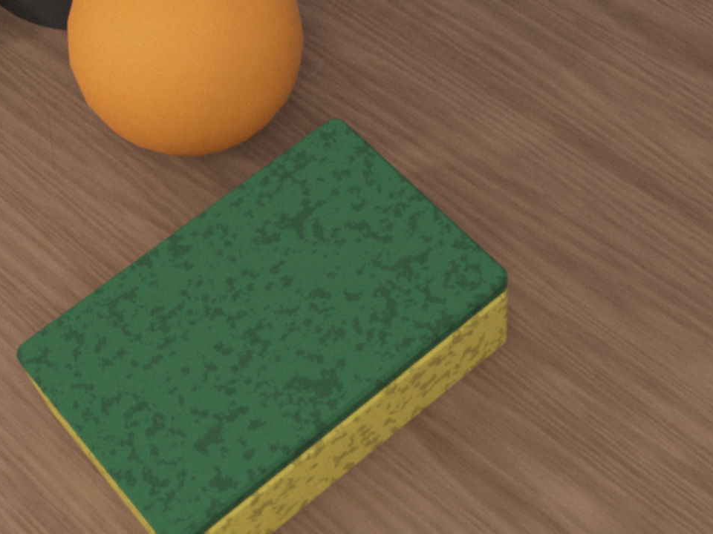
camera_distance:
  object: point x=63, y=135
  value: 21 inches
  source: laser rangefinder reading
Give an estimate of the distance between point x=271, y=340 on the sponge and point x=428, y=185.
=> Around 4 inches
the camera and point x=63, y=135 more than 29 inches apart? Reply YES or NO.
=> NO
